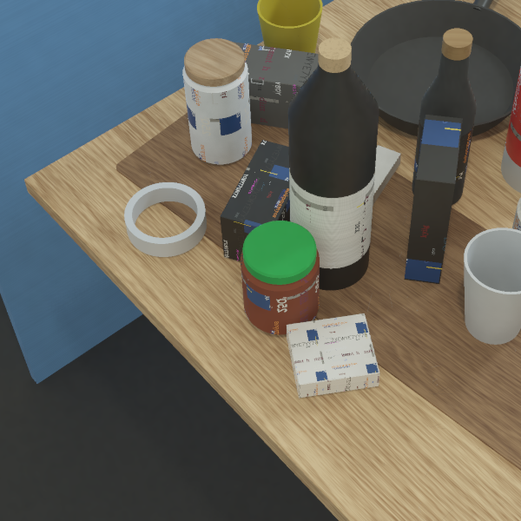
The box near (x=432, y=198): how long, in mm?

188

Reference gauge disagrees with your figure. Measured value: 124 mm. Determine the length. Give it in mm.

124

